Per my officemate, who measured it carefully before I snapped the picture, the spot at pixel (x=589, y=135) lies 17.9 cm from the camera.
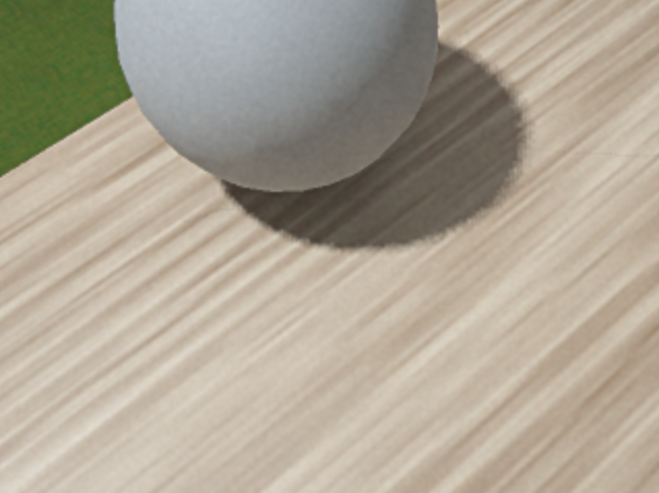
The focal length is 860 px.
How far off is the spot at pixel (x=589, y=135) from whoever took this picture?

17.9 cm.

